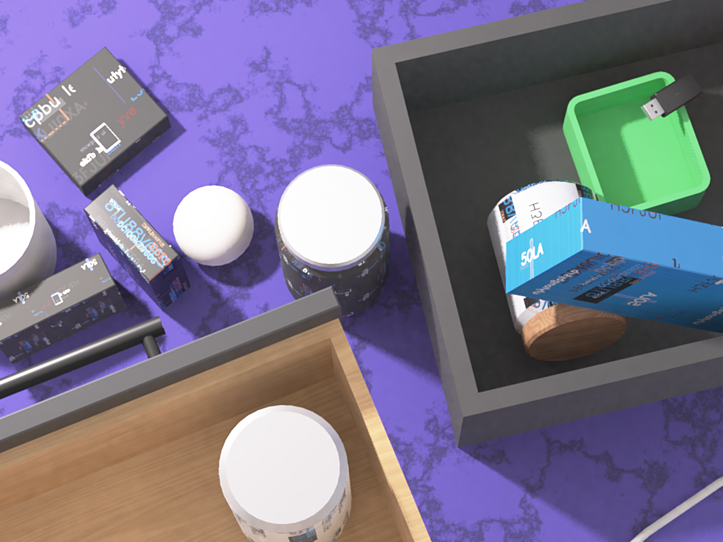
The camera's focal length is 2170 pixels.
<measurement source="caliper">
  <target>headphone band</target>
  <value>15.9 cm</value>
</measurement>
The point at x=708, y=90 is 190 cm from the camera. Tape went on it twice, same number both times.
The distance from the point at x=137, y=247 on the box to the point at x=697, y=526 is 51.9 cm.
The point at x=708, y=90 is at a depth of 190 cm.
